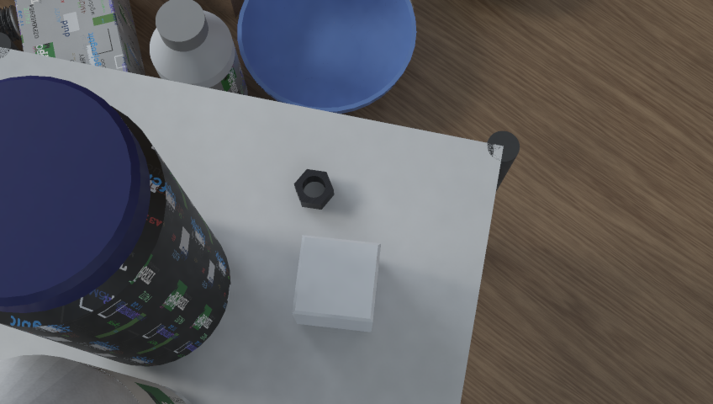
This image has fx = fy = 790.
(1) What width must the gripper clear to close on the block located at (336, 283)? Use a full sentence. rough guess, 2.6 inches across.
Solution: The width of the block located at (336, 283) is 1.3 inches.
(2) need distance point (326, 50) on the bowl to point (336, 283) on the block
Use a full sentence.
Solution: Measured point to point, point (326, 50) on the bowl and point (336, 283) on the block are 12.1 inches apart.
